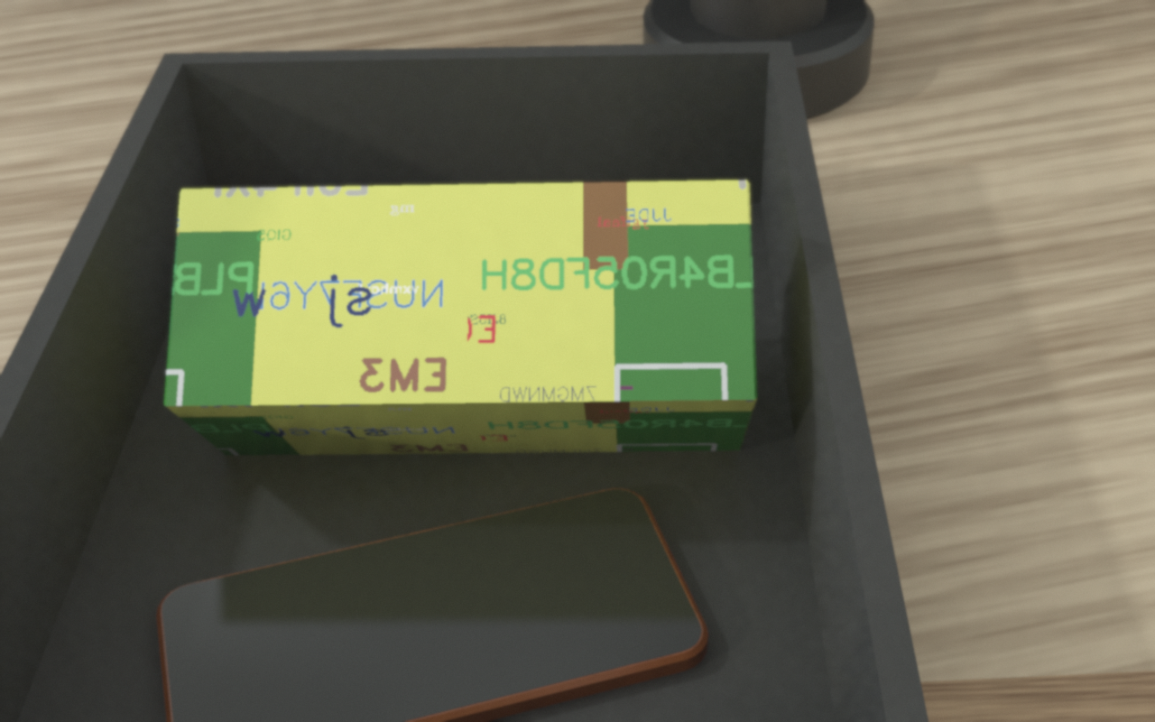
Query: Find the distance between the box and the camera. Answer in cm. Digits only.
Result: 47.1
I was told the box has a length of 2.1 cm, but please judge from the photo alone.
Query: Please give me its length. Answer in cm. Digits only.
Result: 18.3
